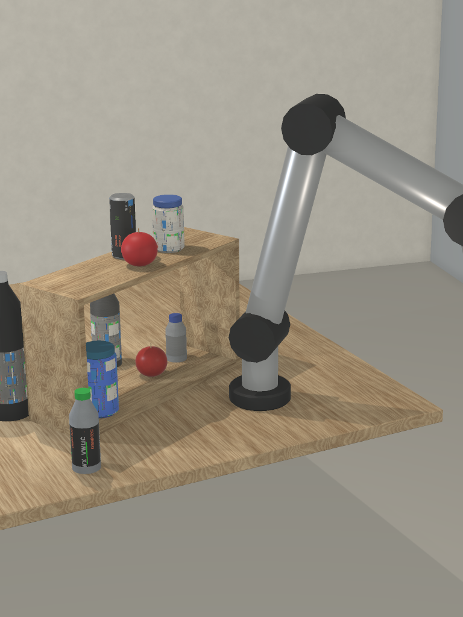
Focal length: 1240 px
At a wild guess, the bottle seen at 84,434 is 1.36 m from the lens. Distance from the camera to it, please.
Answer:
Approximately 2.32 m.
